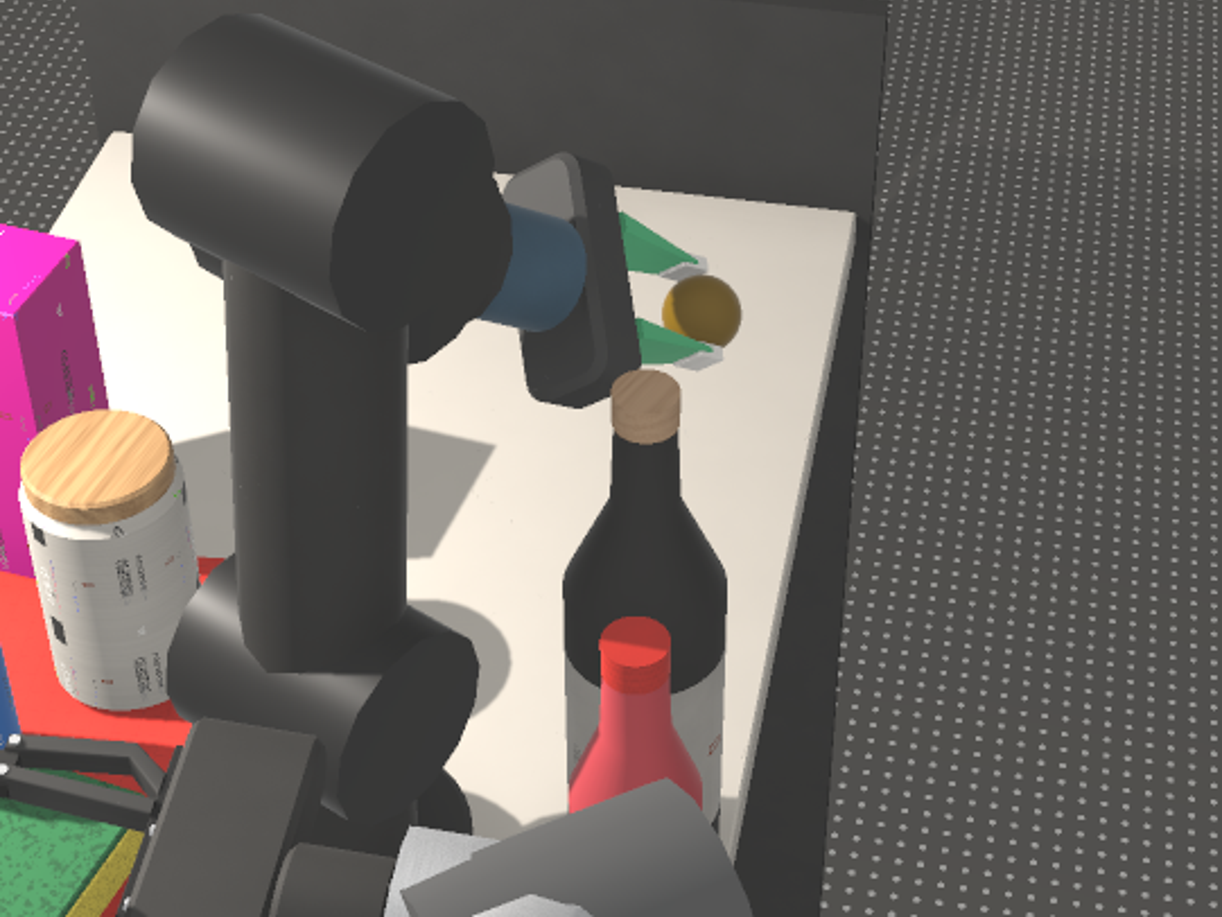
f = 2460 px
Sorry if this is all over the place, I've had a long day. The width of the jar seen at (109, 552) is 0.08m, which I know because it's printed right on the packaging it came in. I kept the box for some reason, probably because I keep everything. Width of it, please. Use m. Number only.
0.08
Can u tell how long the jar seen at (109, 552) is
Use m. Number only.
0.16
